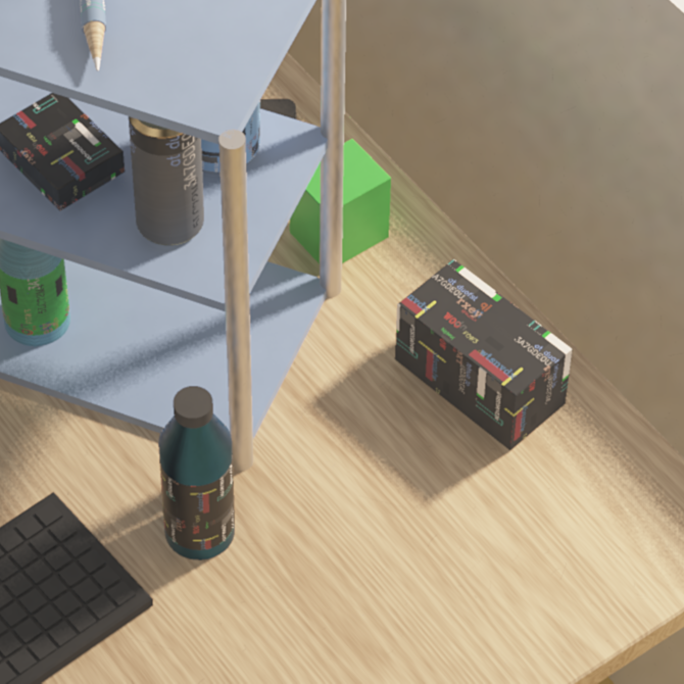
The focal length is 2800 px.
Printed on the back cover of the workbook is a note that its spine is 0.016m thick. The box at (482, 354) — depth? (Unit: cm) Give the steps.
Real size ~ 15.3 cm
Endpoints: (409, 295), (555, 411)
Size in the image = sqrt((555 - 409)**2 + (411 - 295)**2) = 186 px
Distance = focal length * real size / size in the image = 2800 * 15.3 / 186 = 230.3 cm
